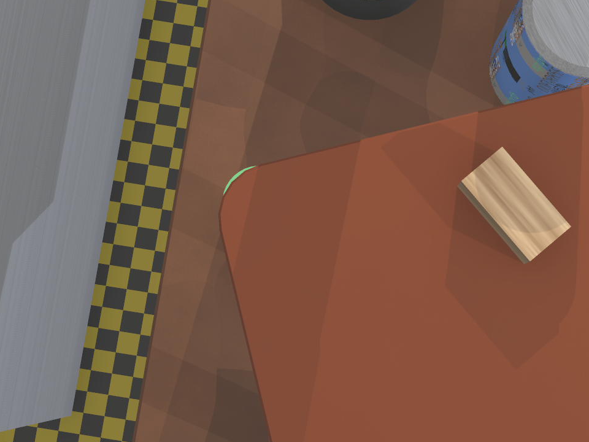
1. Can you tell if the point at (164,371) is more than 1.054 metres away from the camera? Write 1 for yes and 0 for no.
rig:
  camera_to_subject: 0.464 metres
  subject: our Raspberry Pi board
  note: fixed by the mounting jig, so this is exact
0
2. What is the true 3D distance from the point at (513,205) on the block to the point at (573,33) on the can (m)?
around 0.145 metres
